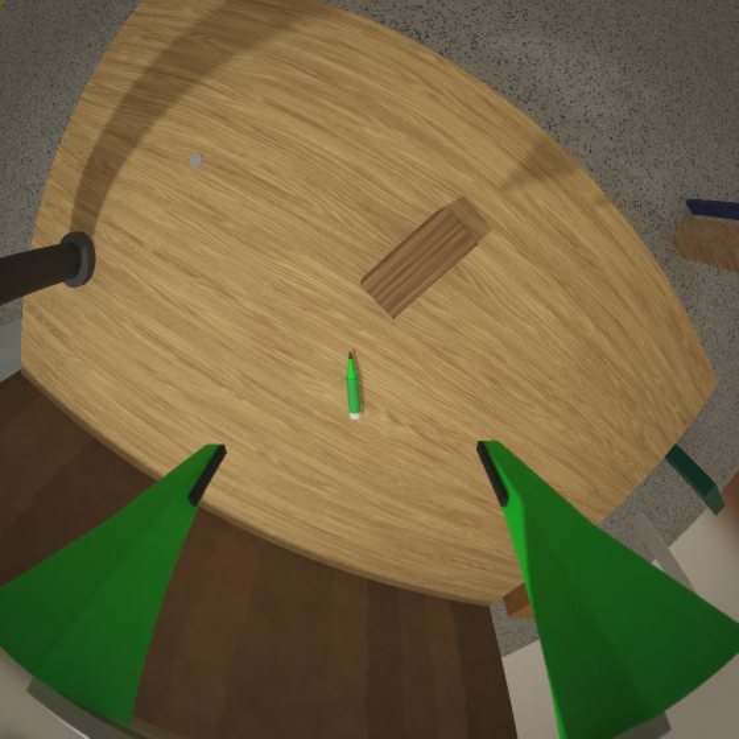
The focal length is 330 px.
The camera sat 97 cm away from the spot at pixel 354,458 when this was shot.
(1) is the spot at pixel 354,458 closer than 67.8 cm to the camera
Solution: no
